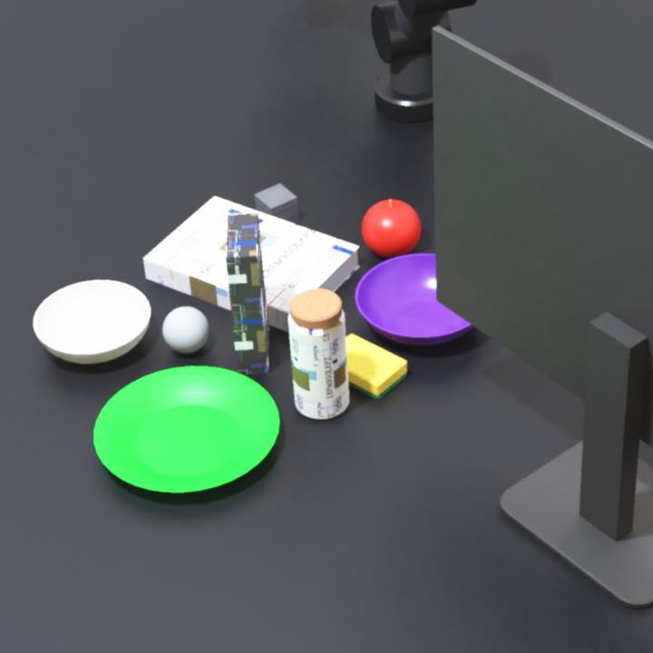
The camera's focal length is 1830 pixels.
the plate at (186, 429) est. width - 0.21 metres
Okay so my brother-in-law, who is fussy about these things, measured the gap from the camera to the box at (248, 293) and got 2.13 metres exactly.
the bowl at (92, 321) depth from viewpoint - 2.3 metres
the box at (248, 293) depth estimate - 2.13 metres
